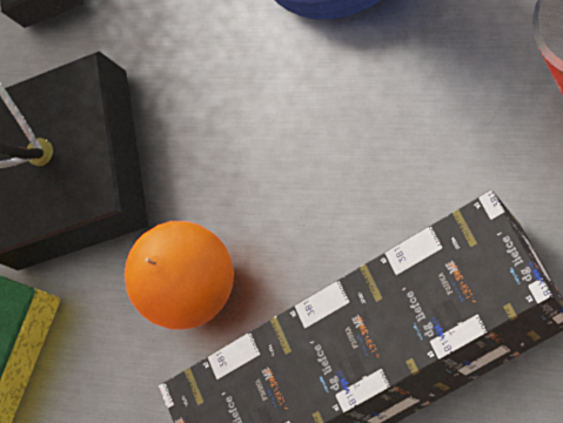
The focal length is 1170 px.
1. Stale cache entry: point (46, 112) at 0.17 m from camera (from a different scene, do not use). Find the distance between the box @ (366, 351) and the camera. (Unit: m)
The camera is 0.662 m from the box @ (366, 351).
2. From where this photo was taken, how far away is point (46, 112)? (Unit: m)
It's roughly 0.848 m from the lens.
